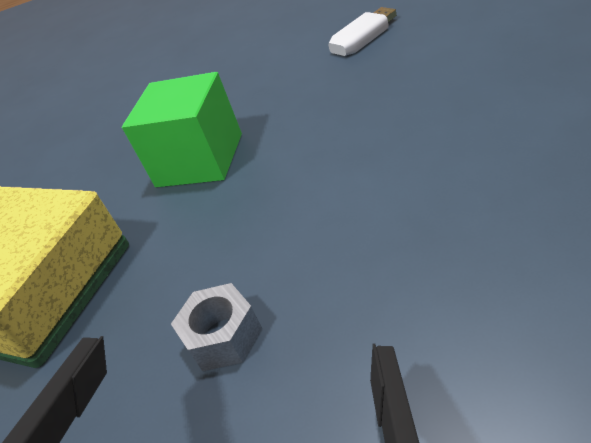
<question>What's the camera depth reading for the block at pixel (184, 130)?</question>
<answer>~26 cm.</answer>
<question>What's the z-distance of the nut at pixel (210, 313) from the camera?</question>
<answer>~20.9 cm.</answer>
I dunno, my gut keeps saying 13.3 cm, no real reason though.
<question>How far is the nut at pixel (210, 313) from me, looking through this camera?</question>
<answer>~20.9 cm.</answer>
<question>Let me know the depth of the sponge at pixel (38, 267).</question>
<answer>~21.5 cm.</answer>
